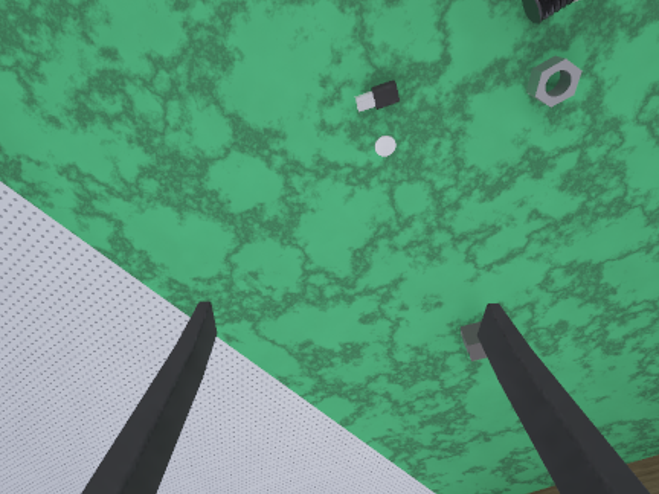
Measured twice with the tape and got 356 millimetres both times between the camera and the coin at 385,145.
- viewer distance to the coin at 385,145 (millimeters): 356
